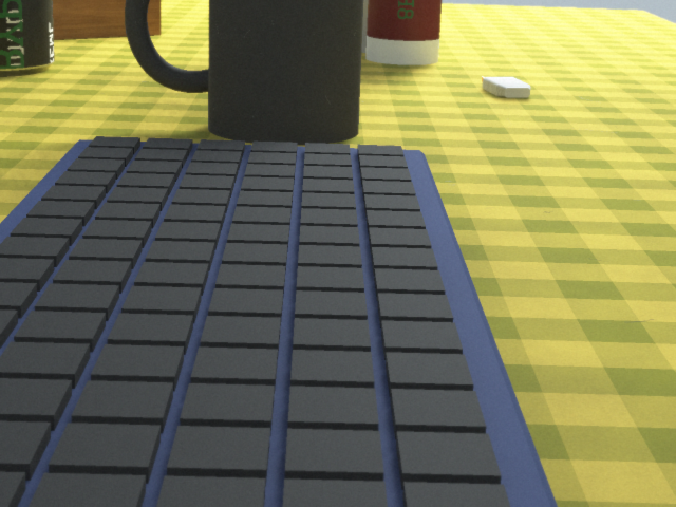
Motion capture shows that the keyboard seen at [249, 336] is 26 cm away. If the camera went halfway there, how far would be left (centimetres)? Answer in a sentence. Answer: It works out to 13 cm.
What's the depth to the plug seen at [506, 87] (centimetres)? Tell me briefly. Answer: 67 cm from the camera.
